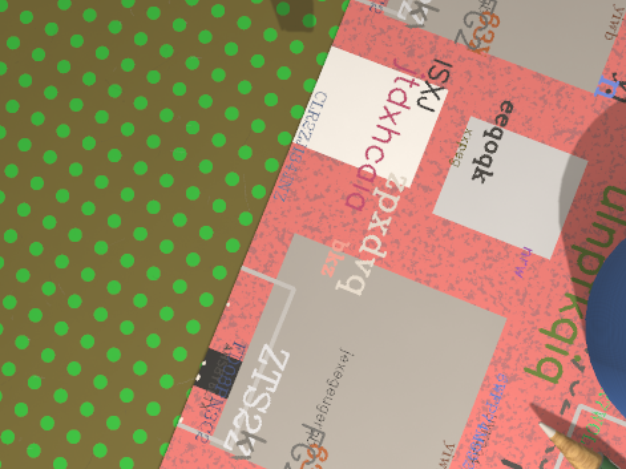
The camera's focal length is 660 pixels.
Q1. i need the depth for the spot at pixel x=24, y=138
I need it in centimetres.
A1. 29.7

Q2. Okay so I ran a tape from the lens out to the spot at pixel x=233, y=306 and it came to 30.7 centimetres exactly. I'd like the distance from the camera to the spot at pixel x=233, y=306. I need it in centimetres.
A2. 30.7

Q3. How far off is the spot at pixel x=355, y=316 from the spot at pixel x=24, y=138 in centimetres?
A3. 18

